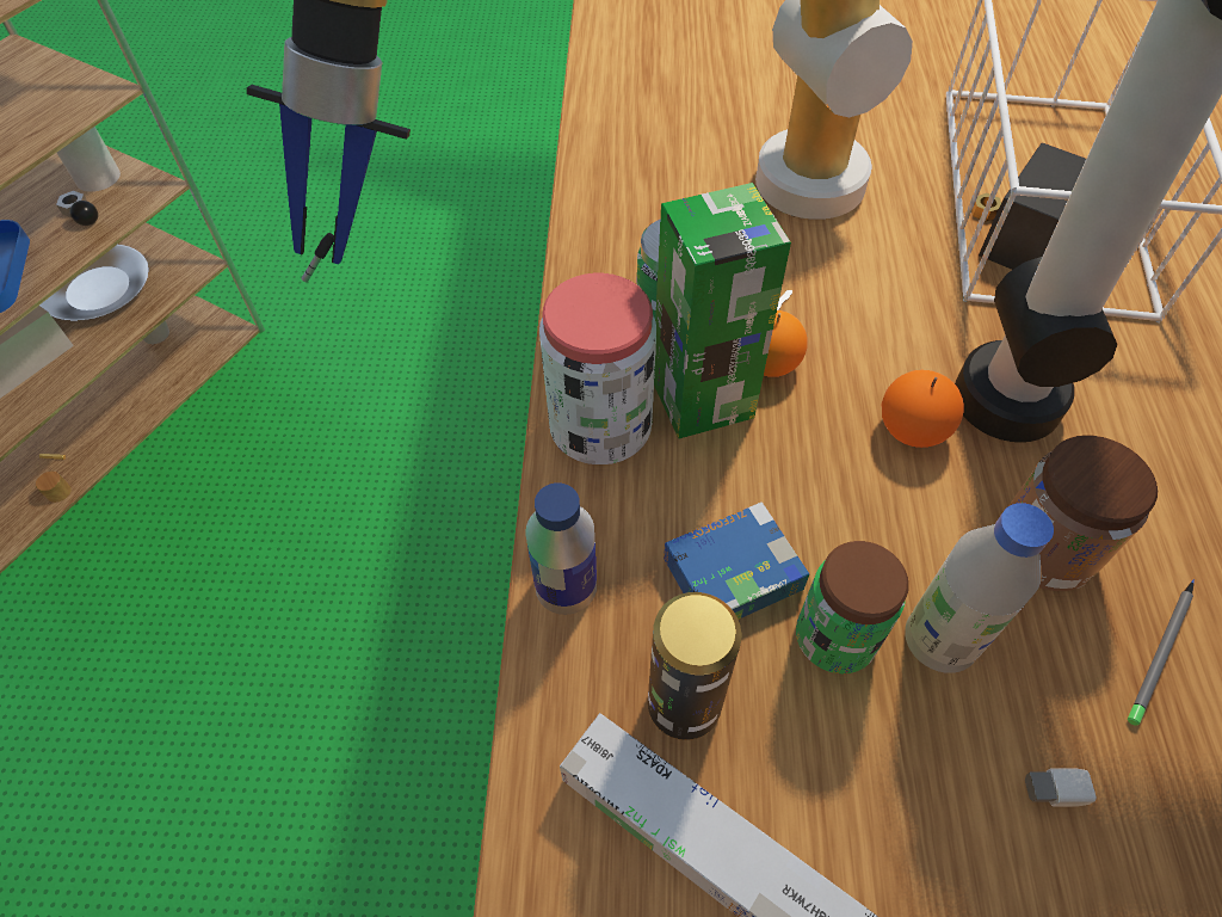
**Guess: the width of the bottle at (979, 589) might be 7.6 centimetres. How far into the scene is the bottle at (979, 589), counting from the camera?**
It's roughly 56 centimetres from the lens.

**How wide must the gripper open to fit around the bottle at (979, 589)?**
The bottle at (979, 589): about 5.4 centimetres.

